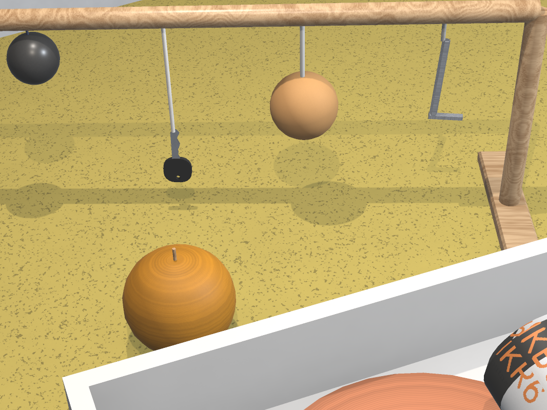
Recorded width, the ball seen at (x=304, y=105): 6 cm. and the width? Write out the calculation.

Actual span ≈ 6.0 cm (from the question)
No estimate is needed, so the answer is 6.0 cm.
